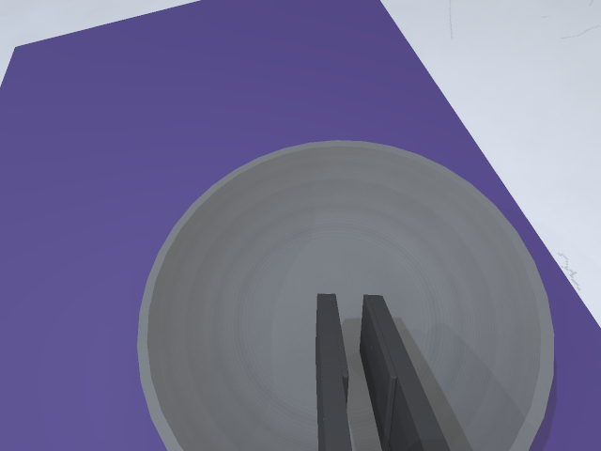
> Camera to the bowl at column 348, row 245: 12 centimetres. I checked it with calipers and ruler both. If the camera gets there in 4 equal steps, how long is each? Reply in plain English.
It works out to 3 centimetres.
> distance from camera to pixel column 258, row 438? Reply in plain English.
The scene depth at pixel column 258, row 438 is 8.7 centimetres.
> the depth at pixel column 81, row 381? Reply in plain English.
Pixel column 81, row 381 is at a depth of 11.2 centimetres.
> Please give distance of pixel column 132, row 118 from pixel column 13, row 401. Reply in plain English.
Measured point to point, pixel column 132, row 118 and pixel column 13, row 401 are 12.7 centimetres apart.
